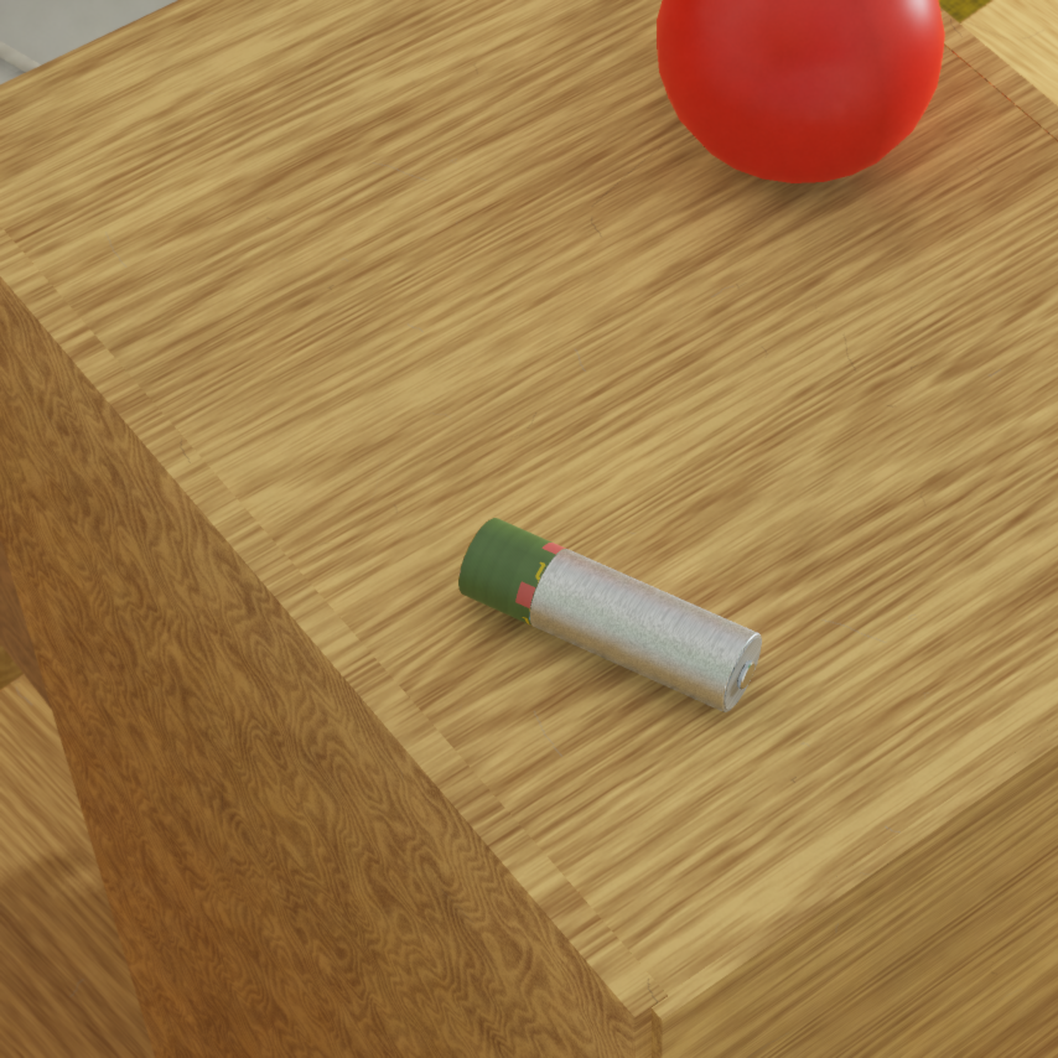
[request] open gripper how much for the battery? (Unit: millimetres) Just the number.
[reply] 18
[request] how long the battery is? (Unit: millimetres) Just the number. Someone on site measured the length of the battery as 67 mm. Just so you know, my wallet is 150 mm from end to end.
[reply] 67
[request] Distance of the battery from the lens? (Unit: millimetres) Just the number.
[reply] 609
